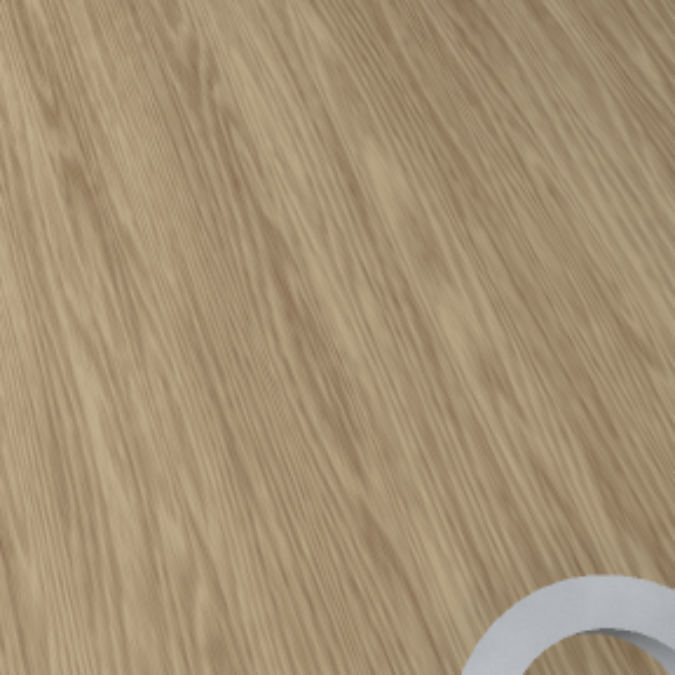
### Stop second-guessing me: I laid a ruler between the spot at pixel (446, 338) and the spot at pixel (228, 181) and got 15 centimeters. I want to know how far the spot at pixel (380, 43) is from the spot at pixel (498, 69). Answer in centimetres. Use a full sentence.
From the spot at pixel (380, 43) to the spot at pixel (498, 69) it is 6.9 centimetres.

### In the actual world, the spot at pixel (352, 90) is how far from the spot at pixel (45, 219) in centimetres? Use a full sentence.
From the spot at pixel (352, 90) to the spot at pixel (45, 219) it is 17.8 centimetres.

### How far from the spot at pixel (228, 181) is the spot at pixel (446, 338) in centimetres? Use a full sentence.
The spot at pixel (446, 338) and the spot at pixel (228, 181) are 15 centimetres apart.

